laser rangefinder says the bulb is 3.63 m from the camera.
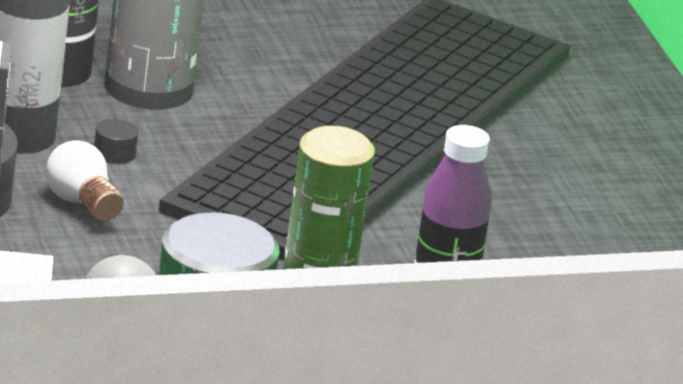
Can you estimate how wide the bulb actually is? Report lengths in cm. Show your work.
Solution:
Depth = 363.0 cm, as given
Endpoints: (58, 196), (106, 172)
Span in pixels = √((106 - 58)² + (196 - 172)²) = 54 px
Focal length ≈ 4520 px
Actual span = depth · span in pixels / focal length = 363.0 · 54 / 4520 = 4.3 cm
